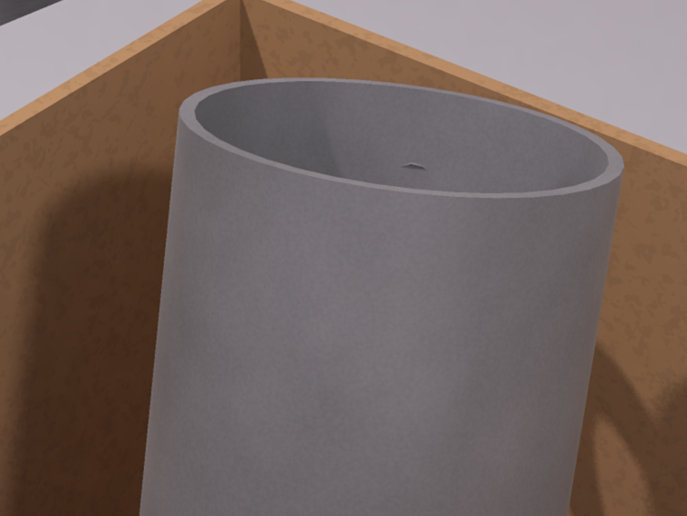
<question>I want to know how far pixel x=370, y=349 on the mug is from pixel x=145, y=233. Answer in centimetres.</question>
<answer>Approximately 18 centimetres.</answer>
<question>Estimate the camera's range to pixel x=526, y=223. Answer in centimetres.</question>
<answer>Approximately 41 centimetres.</answer>
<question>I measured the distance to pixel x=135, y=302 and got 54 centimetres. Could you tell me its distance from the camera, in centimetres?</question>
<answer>54 centimetres.</answer>
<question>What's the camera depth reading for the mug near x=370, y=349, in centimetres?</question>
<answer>Approximately 38 centimetres.</answer>
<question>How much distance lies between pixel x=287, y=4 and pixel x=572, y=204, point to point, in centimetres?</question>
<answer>Approximately 16 centimetres.</answer>
